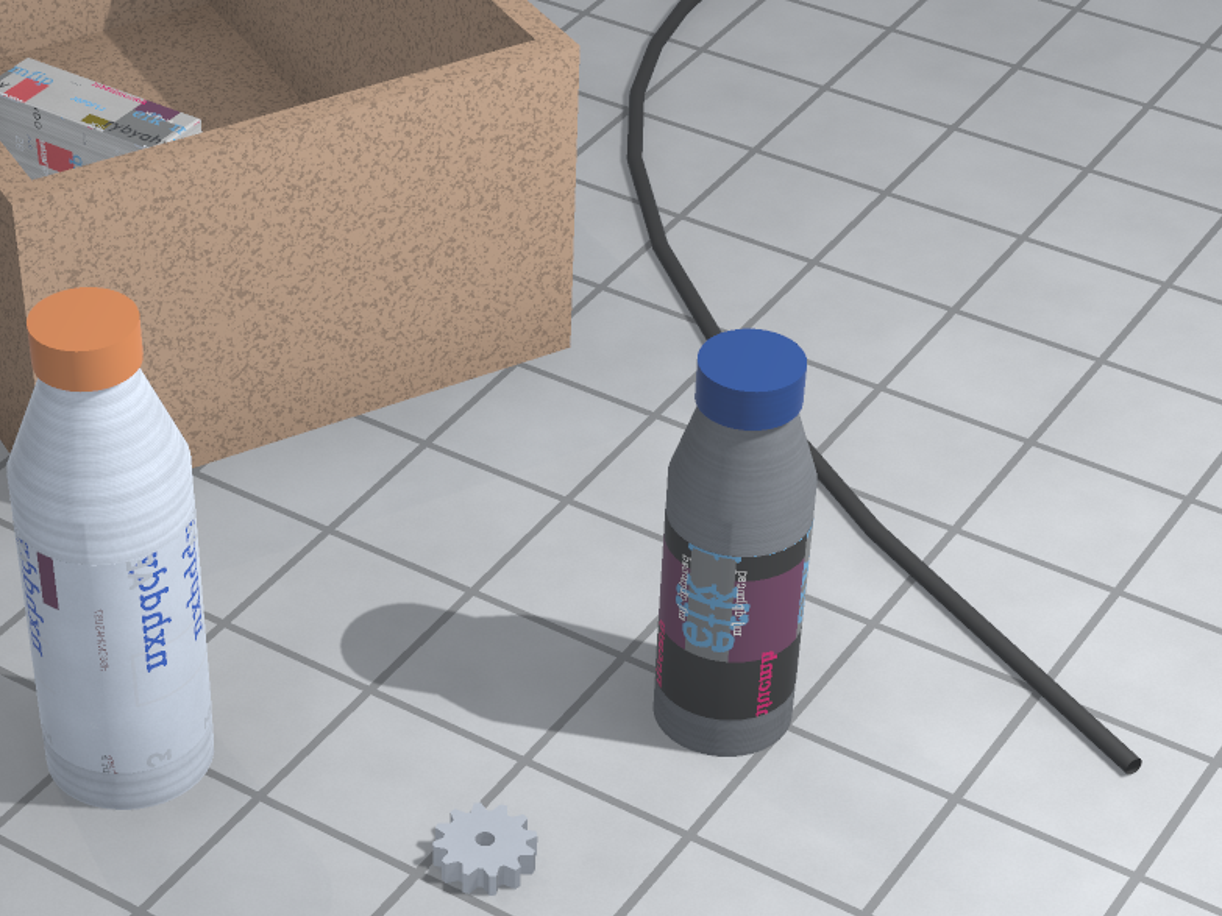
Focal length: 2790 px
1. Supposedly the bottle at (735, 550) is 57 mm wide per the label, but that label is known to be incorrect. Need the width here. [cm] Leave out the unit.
4.1
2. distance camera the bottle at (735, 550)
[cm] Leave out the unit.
78.4
